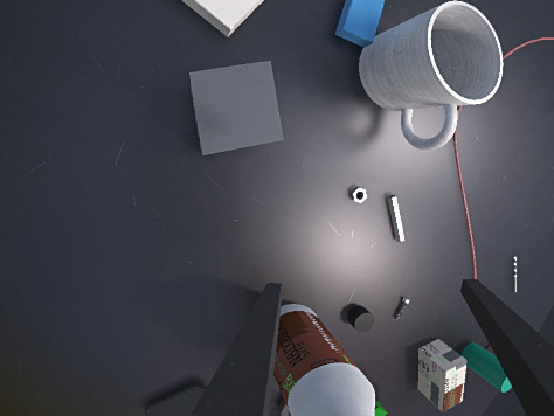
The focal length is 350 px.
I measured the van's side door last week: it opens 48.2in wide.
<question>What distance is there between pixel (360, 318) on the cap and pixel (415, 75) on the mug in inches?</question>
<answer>Pixel (360, 318) on the cap and pixel (415, 75) on the mug are 9.2in apart.</answer>
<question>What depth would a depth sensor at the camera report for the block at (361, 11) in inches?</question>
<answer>Measured from the camera, the block at (361, 11) is 10.7in away.</answer>
